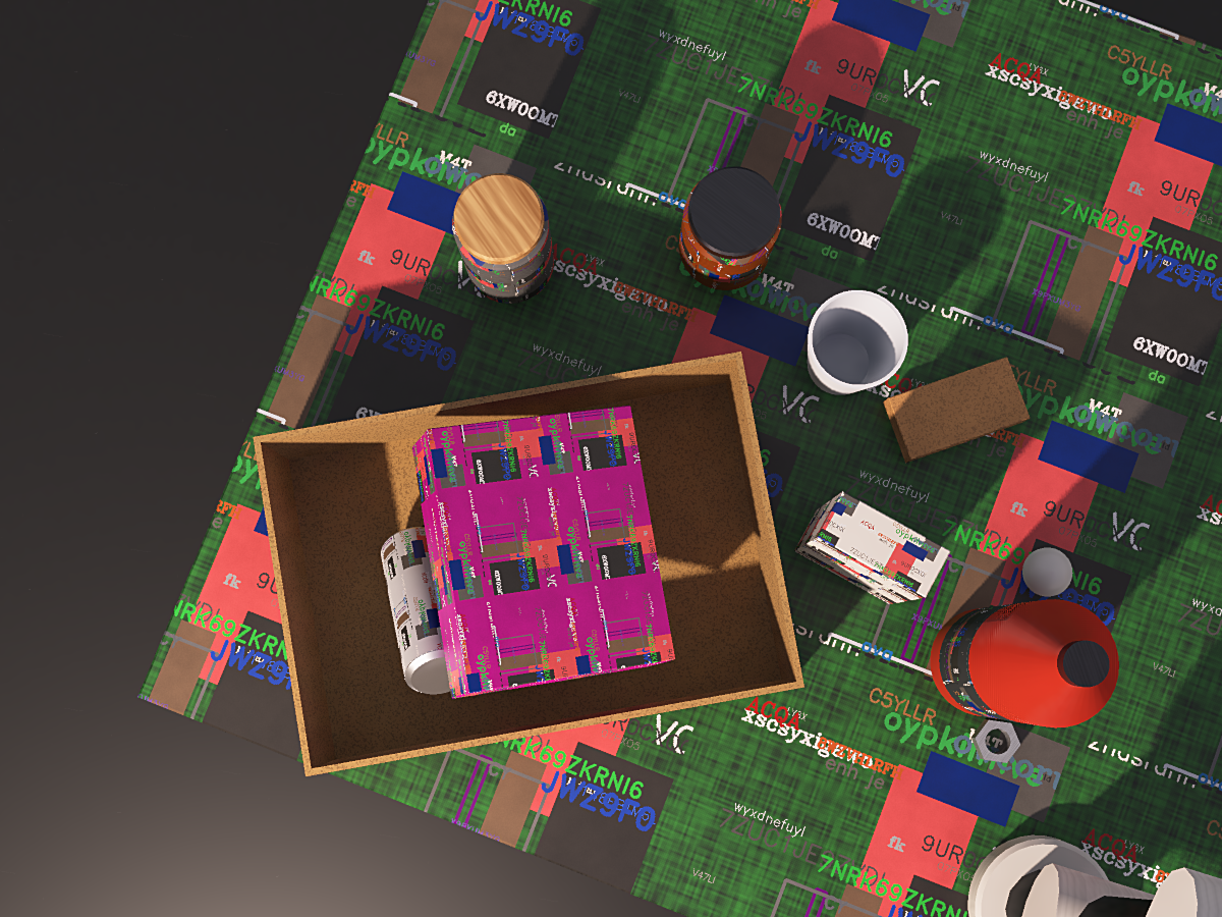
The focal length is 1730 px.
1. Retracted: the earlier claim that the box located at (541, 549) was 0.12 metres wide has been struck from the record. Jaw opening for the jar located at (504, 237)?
Probably around 0.07 metres.
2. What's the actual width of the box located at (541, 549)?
I'd put it at 0.17 metres.
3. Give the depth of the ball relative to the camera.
Somewhere near 1.4 metres.
